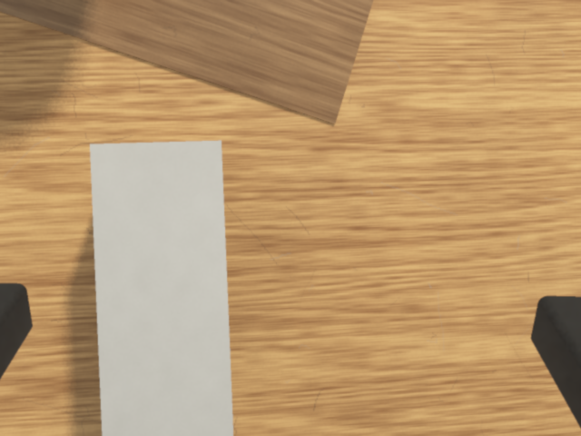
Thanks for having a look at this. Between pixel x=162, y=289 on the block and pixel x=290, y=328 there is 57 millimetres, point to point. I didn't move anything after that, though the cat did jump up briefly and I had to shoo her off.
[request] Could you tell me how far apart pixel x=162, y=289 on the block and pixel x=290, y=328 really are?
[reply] 57 millimetres
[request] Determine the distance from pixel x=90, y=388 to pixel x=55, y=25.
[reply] 106 millimetres
